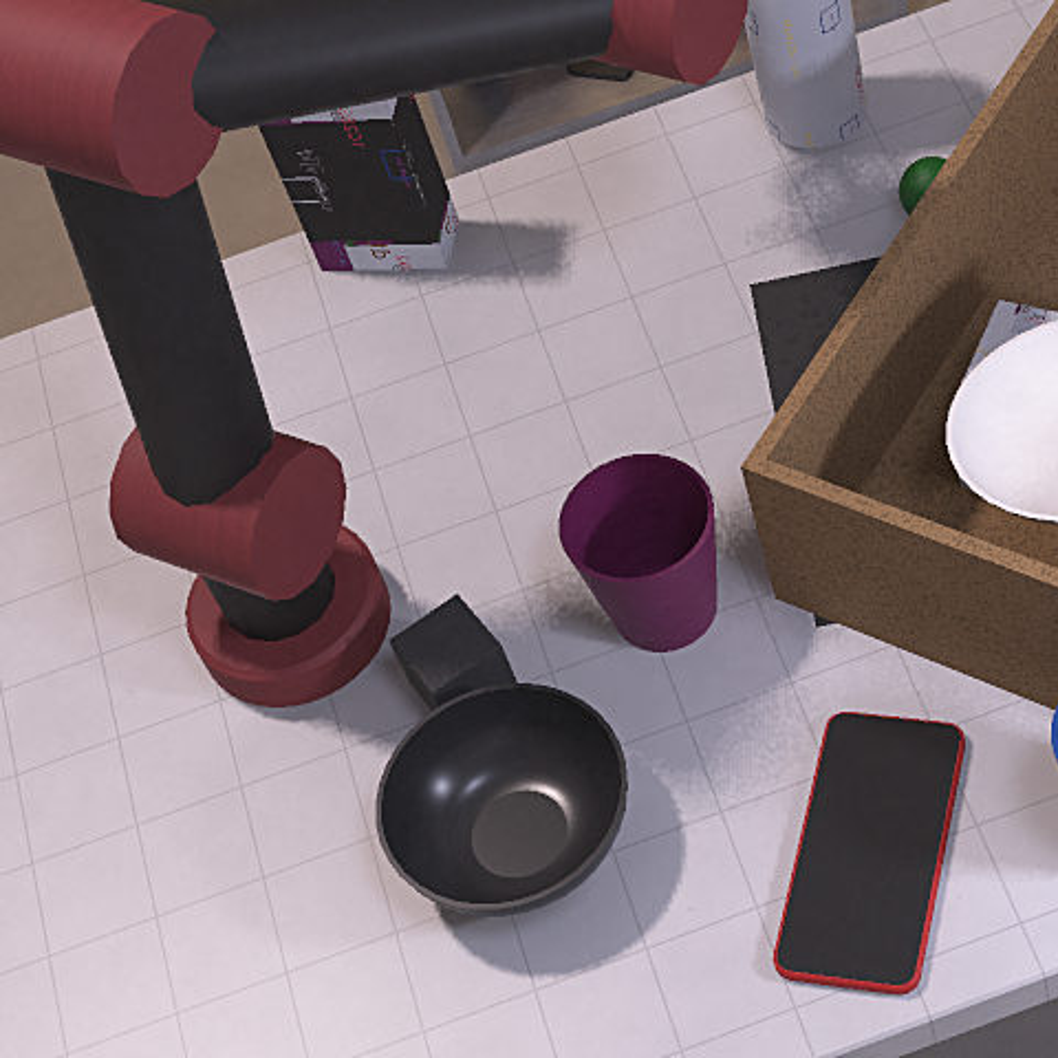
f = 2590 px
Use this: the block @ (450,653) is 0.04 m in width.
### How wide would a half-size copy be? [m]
0.02

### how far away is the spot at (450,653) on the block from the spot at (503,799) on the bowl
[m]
0.06

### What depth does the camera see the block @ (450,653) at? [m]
1.08

